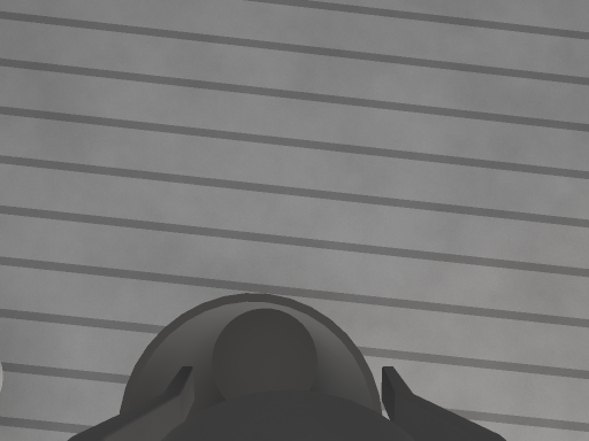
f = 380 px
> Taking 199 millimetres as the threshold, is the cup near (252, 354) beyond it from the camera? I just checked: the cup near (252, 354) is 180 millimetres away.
No
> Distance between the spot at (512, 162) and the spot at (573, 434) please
Straight line: 134 millimetres.
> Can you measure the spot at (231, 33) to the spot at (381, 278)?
I get 144 millimetres.
